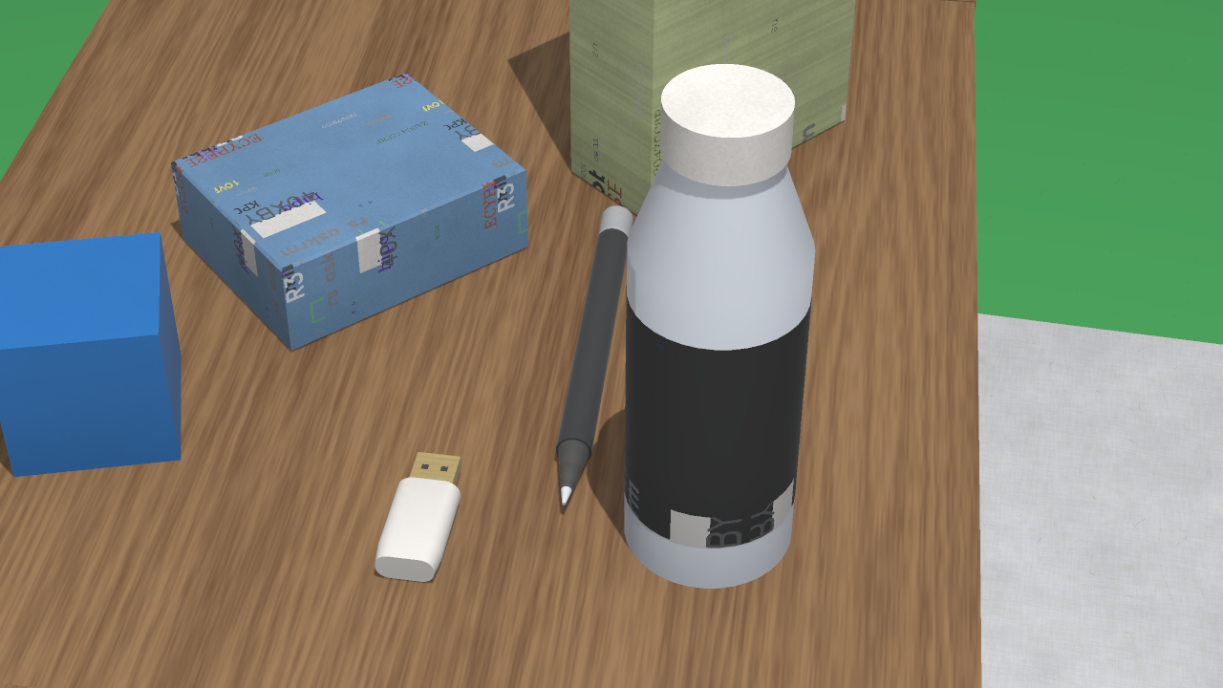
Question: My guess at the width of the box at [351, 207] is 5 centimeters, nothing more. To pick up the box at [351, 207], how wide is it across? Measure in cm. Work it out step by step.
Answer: Depth ≈ 63.3 cm
Endpoints: (210, 265), (491, 142)
Apparent size = √((491 - 210)² + (265 - 142)²) = 307 px
Focal length ≈ 2080 px
Physical size = depth × apparent size / focal length = 63.3 × 307 / 2080 = 9.3 cm
